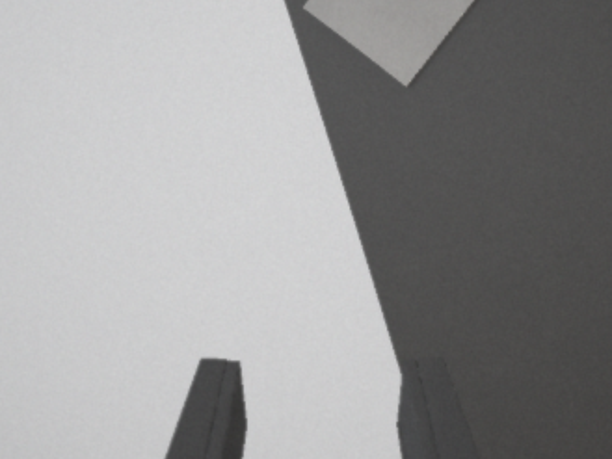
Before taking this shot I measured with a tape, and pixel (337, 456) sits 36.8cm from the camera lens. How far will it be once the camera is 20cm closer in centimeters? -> 16.8
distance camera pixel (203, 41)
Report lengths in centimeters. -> 31.8
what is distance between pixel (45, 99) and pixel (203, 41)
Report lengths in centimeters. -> 13.8
